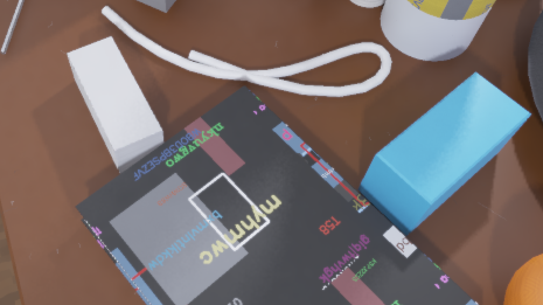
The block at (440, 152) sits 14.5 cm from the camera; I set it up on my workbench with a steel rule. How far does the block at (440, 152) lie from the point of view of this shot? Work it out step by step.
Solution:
Depth ≈ 14.5 cm (as stated)
There's nothing to calculate: the depth is 14.5 cm.
